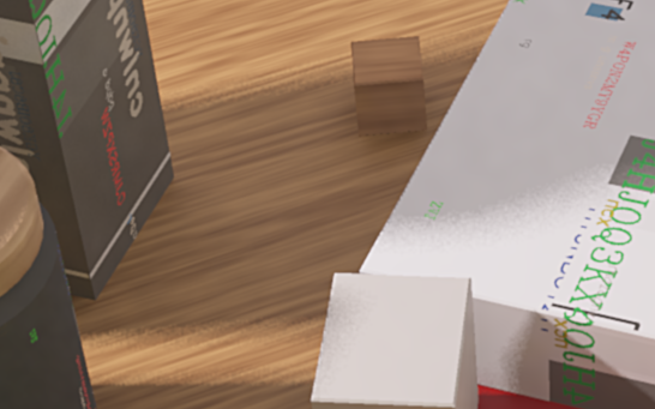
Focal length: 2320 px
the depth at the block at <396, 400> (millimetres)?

The camera sees the block at <396, 400> at a depth of 672 millimeters.

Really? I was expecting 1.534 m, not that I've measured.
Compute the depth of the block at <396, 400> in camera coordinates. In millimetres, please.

The depth of the block at <396, 400> is 672 millimeters.

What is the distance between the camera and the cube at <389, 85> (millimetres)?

Relative to the camera, the cube at <389, 85> sits at a depth of 828 millimeters.

